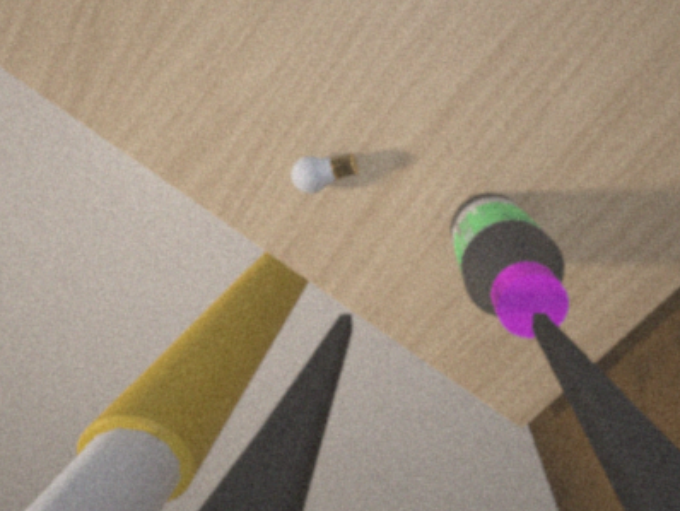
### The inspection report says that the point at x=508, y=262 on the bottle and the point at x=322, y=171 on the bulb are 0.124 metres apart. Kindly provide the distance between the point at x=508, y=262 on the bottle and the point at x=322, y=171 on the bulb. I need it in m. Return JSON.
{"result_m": 0.124}

